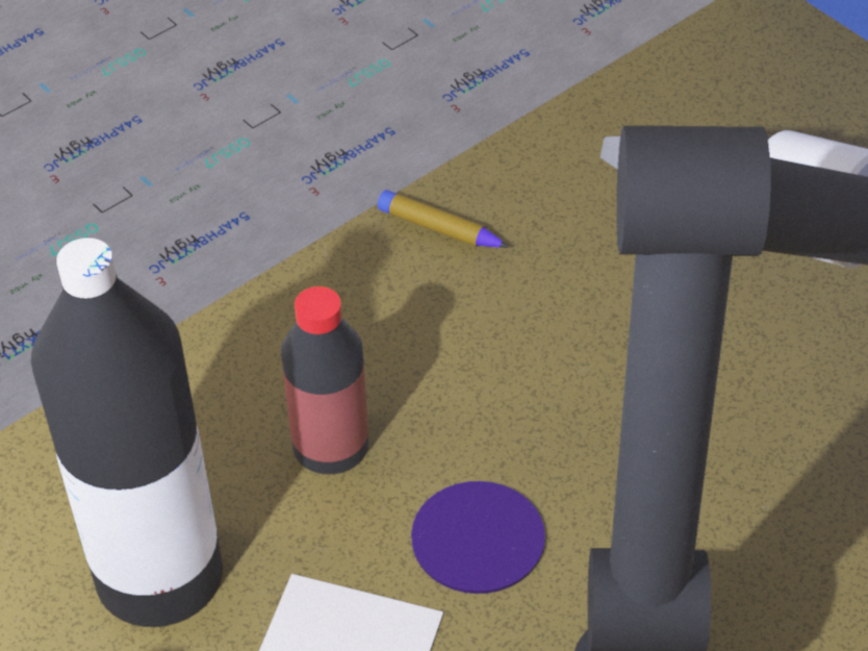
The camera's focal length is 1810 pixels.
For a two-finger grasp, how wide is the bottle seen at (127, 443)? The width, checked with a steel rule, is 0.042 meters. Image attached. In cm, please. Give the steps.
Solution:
Real size: about 4.2 cm (your figure)
So the width is 4.2 cm.
